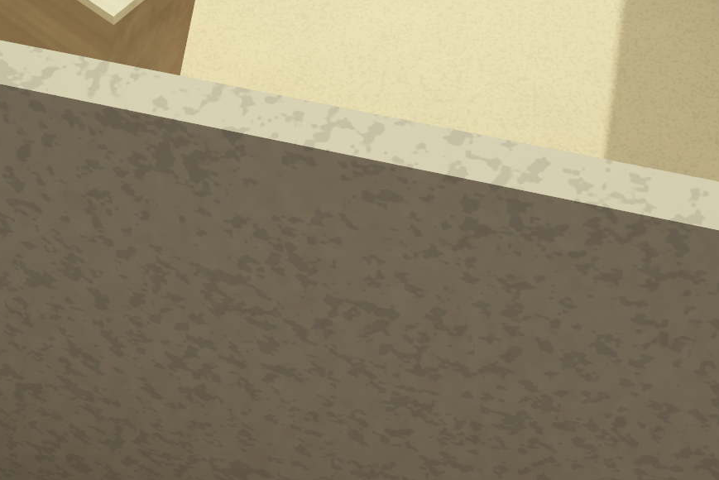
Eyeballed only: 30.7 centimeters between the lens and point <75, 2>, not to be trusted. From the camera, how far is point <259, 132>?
about 15.4 centimeters
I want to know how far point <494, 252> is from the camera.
about 15.9 centimeters
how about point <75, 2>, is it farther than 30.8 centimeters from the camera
no
